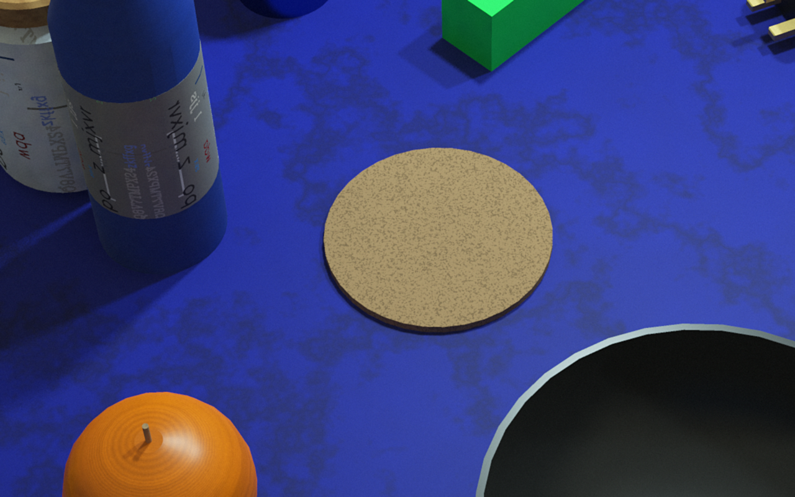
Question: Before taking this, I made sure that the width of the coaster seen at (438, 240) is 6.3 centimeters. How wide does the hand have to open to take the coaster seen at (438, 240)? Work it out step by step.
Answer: Physical span ~ 6.3 cm, as given
So the width is 6.3 cm.
